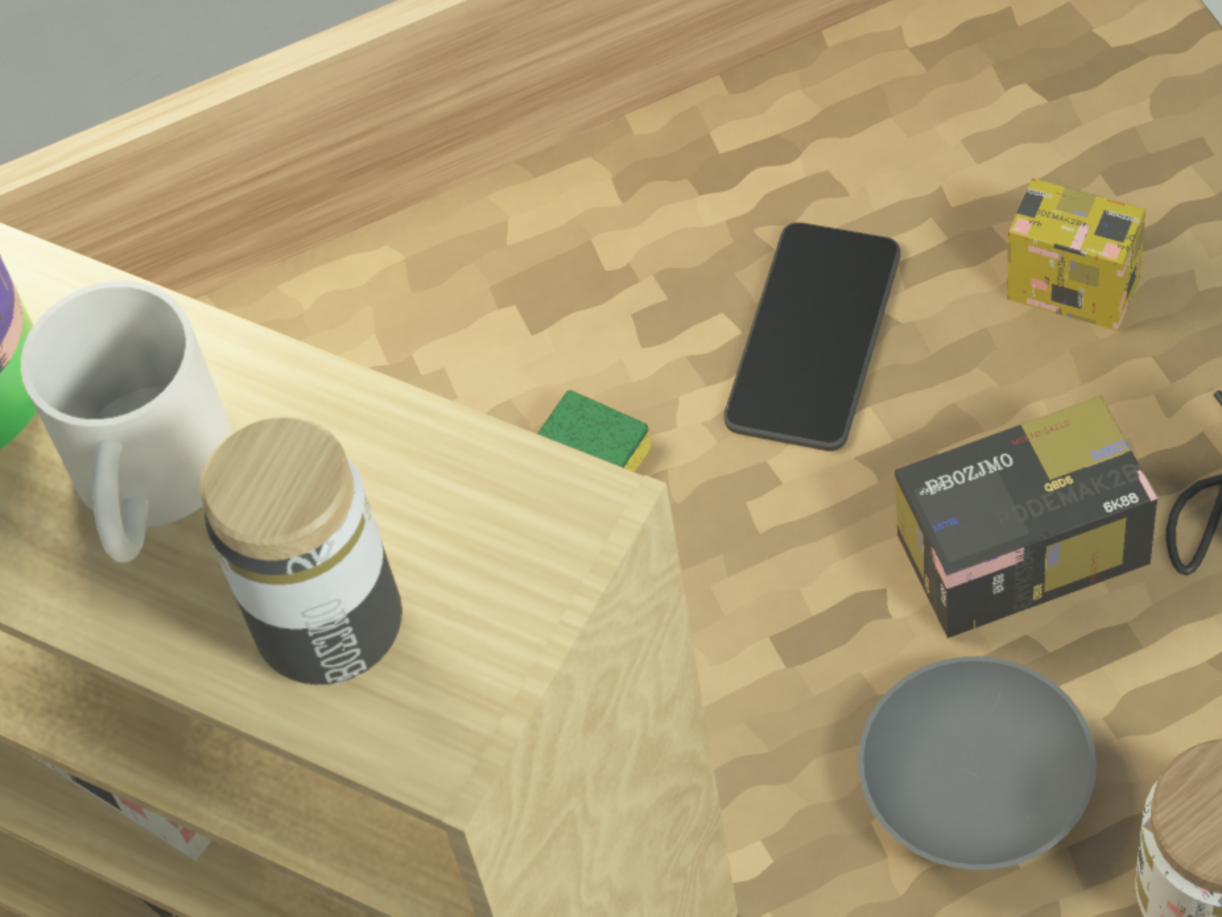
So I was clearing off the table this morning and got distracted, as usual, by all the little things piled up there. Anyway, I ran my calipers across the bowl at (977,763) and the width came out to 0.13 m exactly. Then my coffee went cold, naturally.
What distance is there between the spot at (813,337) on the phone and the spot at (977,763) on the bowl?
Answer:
Approximately 0.3 m.
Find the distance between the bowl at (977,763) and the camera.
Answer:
Approximately 1.63 m.
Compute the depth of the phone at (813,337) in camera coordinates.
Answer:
Approximately 1.79 m.
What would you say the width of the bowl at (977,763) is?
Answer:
0.13 m.
